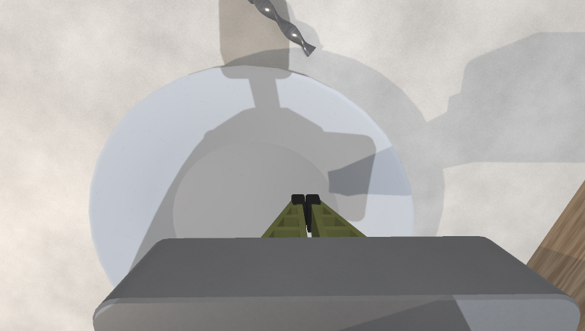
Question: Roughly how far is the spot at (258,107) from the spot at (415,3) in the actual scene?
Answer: 115 millimeters

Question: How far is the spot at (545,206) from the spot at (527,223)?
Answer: 17 millimeters

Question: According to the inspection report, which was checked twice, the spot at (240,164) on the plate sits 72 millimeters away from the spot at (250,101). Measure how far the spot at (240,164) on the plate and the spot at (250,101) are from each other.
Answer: 72 millimeters

